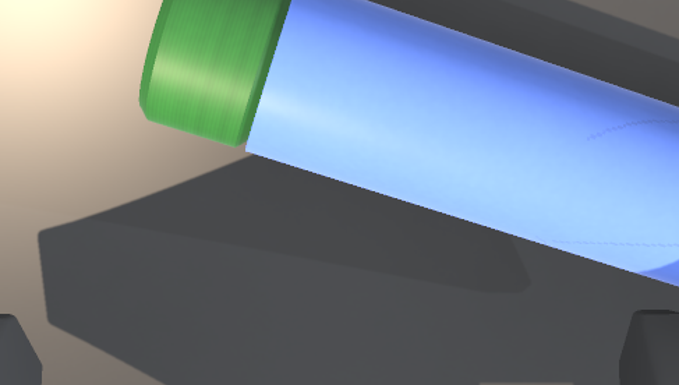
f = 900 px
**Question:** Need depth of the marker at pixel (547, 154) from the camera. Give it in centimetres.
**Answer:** approximately 8.2 centimetres

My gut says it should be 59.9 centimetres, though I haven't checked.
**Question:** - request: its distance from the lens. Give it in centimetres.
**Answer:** approximately 8.2 centimetres

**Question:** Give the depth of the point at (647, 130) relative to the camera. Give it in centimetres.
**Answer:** approximately 8.4 centimetres

